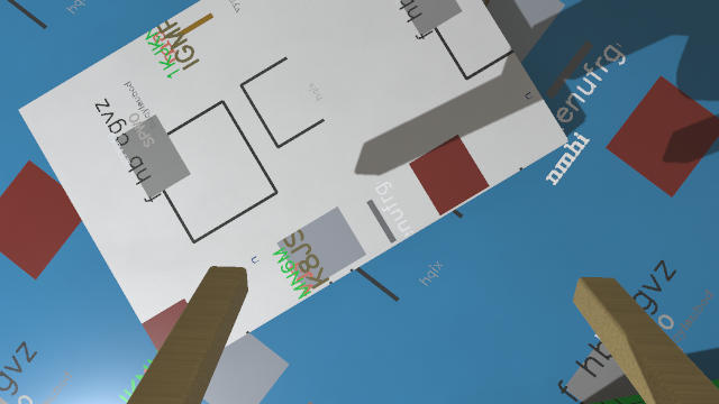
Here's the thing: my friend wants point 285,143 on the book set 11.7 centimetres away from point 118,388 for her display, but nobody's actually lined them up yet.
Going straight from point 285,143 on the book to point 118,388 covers 13.5 centimetres.
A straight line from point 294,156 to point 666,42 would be 17.5 centimetres long.
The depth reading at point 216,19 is 19.3 centimetres.
